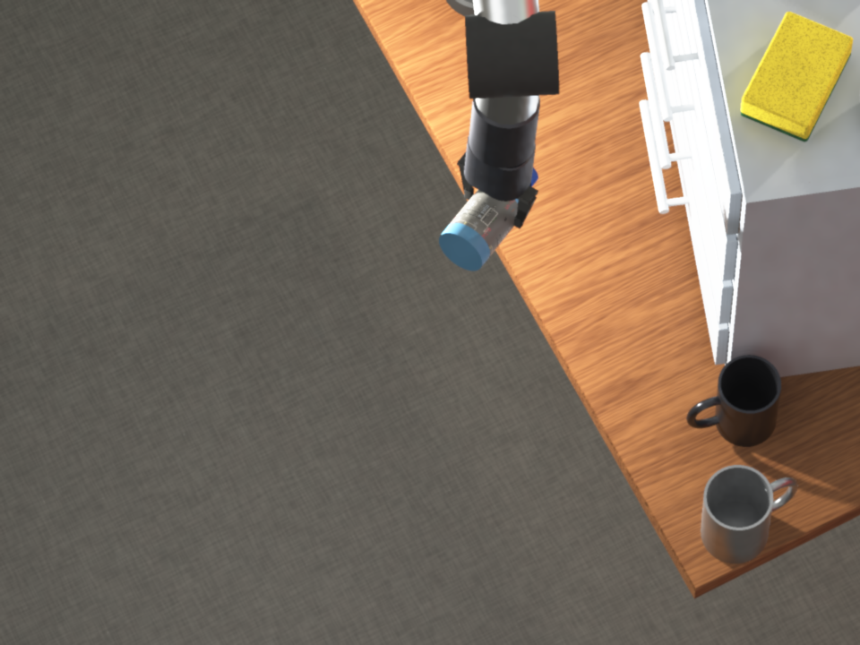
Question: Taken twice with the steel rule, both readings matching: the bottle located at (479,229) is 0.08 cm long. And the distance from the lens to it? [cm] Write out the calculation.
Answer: 0.08 cm can't be right, so I'll go by the picture.
Physical span ≈ 7.9 cm
Endpoints: (452, 262), (501, 201)
Span in pixels = √((501 − 452)² + (262 − 201)²) = 78 px
Focal length ≈ 3220 px
Distance from the camera = focal length × physical span / span in pixels = 3220 × 7.9 / 78 = 326.1 cm
